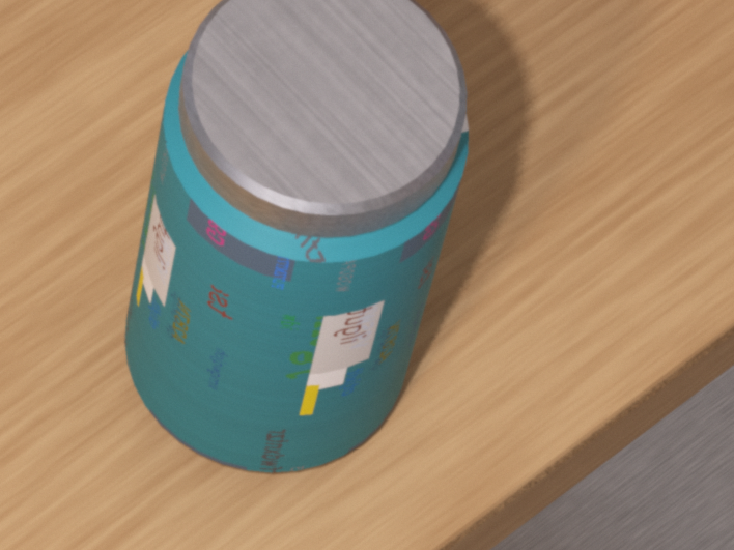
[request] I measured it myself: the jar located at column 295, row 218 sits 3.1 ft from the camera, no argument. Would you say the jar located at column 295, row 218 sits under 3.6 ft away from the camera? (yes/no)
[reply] Yes
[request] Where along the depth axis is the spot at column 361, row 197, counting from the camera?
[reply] Approximately 3.1 ft
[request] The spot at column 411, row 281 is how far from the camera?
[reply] Approximately 3.2 ft
